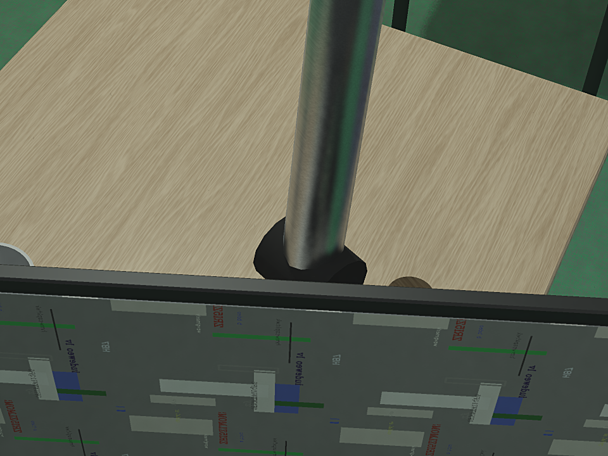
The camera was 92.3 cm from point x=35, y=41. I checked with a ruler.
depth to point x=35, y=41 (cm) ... 92.3
